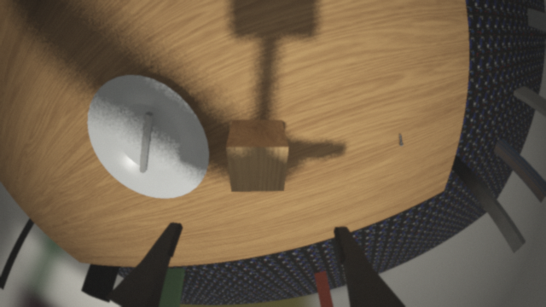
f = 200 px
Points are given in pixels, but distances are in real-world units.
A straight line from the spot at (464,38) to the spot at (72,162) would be 56 centimeters long.
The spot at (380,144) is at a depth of 22 centimeters.
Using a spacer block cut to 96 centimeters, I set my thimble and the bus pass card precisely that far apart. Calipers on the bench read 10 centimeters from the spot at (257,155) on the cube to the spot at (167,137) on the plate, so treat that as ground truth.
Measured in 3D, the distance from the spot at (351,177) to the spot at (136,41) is 27 centimeters.
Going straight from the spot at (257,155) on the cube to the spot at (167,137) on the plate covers 10 centimeters.
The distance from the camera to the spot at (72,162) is 19 centimeters.
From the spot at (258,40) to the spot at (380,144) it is 17 centimeters.
